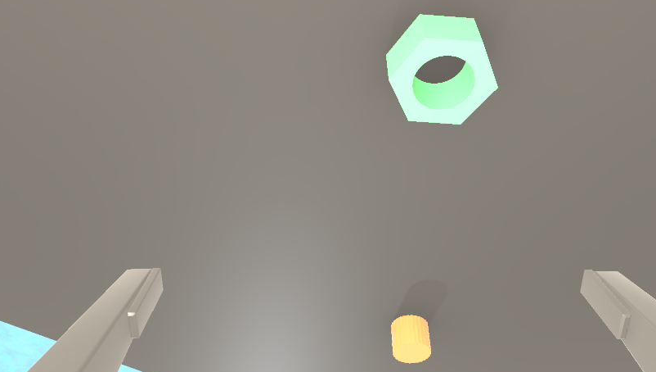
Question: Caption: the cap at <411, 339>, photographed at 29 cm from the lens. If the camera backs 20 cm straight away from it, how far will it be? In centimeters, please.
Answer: 49

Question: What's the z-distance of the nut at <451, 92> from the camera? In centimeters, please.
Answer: 20

